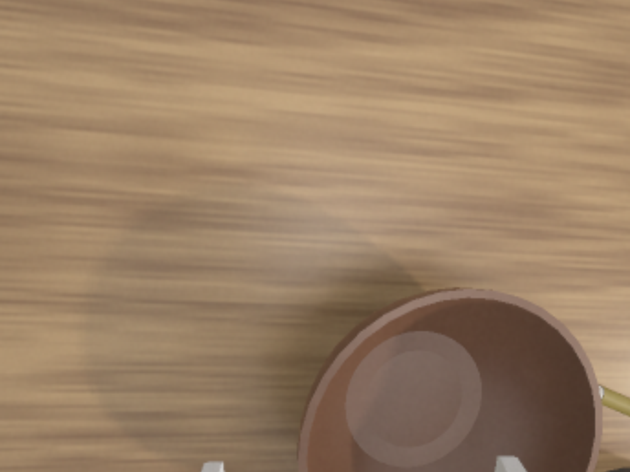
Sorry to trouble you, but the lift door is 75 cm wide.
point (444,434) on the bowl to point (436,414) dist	1.1 cm
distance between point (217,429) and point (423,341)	9.5 cm
